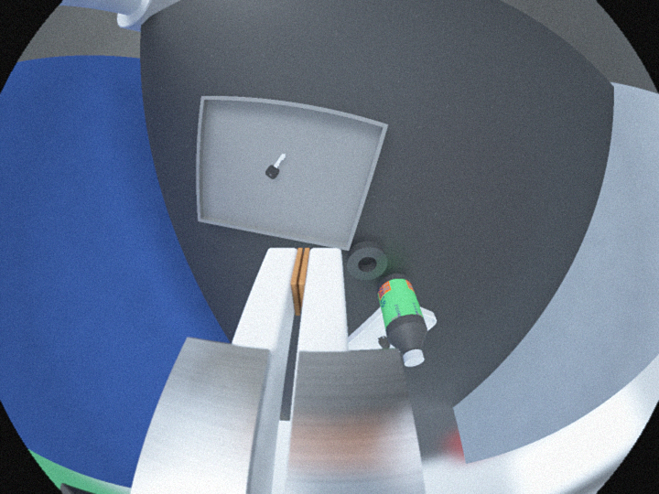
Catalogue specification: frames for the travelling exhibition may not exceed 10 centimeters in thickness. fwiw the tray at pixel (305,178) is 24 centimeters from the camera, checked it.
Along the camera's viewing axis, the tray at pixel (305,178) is 24 centimeters out.
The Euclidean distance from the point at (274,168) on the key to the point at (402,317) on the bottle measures 22 centimeters.
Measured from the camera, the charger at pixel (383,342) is 38 centimeters away.
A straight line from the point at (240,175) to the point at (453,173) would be 25 centimeters long.
